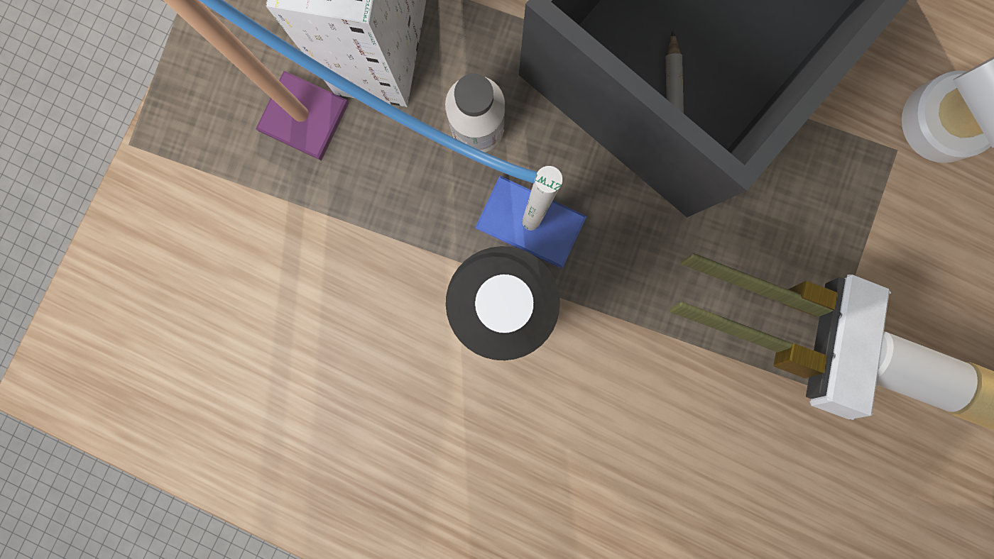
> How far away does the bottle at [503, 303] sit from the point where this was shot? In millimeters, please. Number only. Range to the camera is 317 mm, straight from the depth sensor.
317
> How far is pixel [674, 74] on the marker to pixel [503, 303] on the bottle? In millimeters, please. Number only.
299
